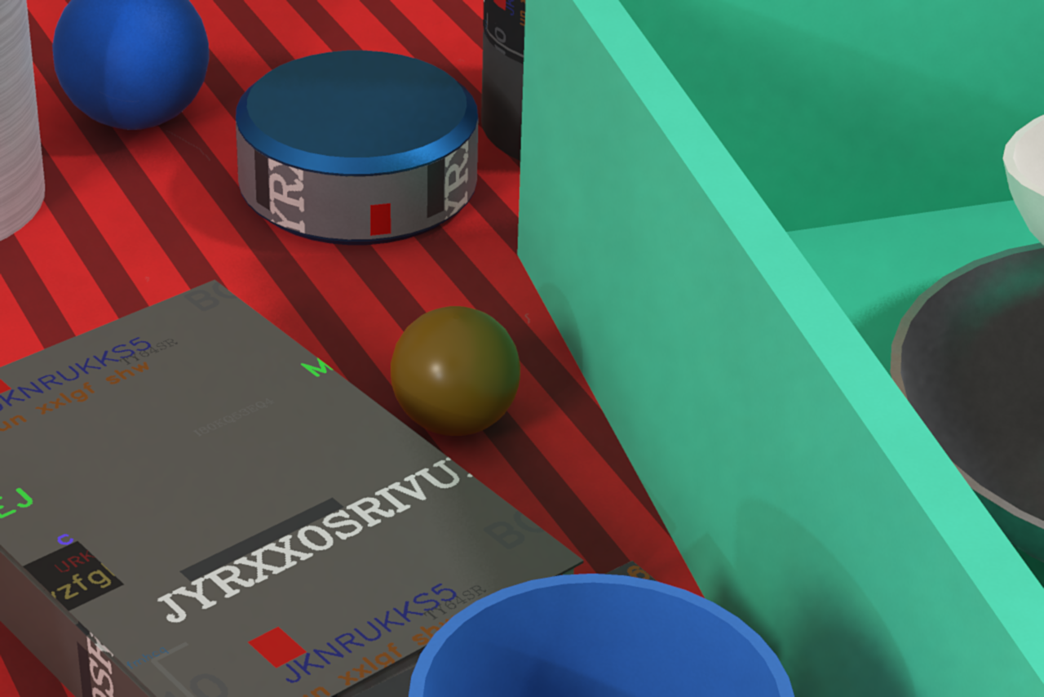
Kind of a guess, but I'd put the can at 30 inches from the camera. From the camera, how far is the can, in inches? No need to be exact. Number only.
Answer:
32
